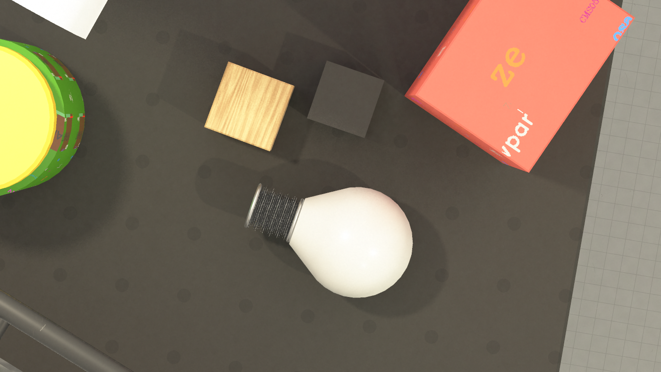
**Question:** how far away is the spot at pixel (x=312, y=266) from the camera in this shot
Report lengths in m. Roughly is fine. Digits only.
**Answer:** 1.27

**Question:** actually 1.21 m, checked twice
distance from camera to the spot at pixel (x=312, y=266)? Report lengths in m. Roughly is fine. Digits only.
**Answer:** 1.21

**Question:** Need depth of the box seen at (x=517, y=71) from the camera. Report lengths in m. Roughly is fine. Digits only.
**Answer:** 1.08

